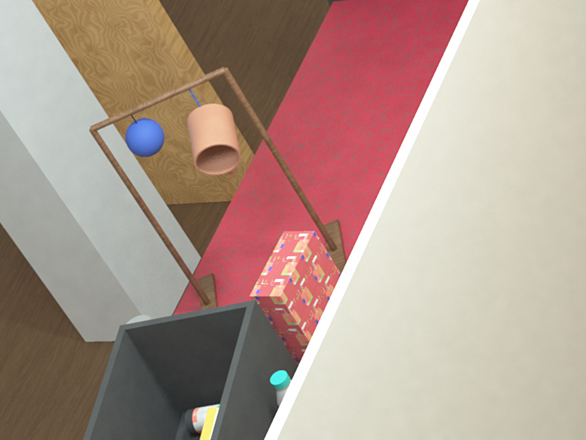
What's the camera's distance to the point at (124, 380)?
4.35 meters
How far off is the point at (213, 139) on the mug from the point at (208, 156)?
0.08 meters
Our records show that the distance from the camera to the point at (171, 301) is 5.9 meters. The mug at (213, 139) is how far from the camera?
4.38 meters
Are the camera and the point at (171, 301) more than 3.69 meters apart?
Yes
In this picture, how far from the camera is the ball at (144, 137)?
4.43 meters
